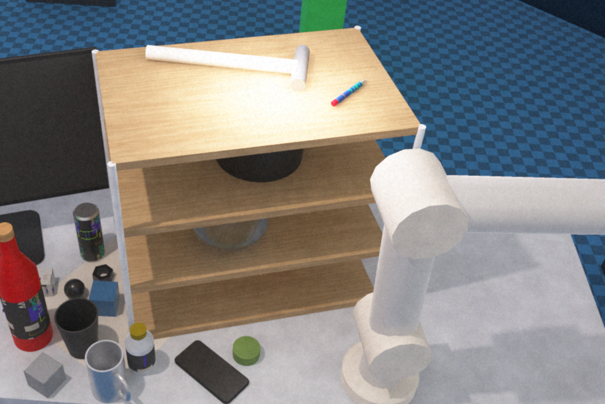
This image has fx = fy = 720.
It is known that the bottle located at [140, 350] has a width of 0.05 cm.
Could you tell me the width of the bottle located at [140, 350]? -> It looks closer to 0.05 metres, so I'd double-check that 0.05 cm.
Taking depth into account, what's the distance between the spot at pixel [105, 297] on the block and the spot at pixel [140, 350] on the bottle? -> Estimated: 0.17 metres.
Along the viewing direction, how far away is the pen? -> That's 1.23 metres.
